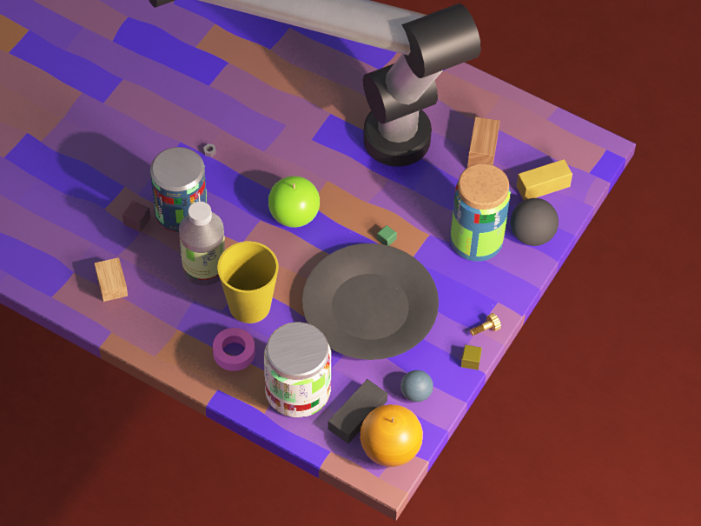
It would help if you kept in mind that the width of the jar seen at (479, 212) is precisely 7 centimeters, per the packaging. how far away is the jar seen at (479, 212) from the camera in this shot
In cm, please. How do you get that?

Actual size = 7.0 cm (given)
Opposite edges: (453, 209), (506, 215)
Size in pixels = sqrt((506 - 453)^2 + (215 - 209)^2) = 53 px
Focal length: about 2040 px
Distance = focal length * actual size / size in pixels = 2040 * 7.0 / 53 = 269.4 cm
